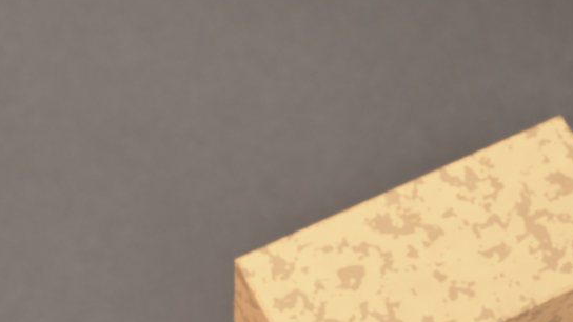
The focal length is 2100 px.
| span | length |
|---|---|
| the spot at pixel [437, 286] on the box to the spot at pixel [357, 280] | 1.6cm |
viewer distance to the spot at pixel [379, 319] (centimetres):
42.1
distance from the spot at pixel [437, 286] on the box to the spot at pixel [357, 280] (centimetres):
1.6
